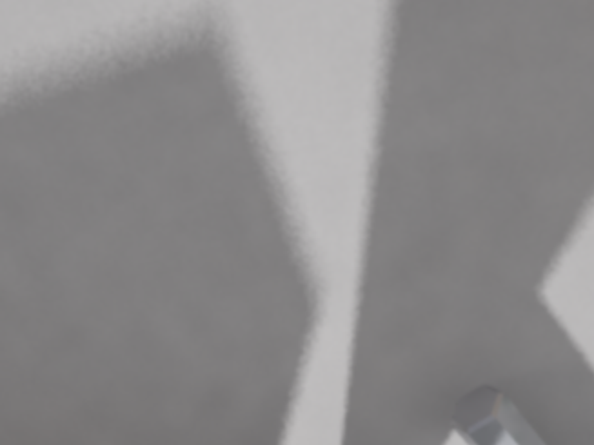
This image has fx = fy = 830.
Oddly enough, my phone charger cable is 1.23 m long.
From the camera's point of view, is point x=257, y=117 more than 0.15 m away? No.
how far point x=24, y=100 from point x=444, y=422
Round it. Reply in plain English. Estimated: 0.07 m.
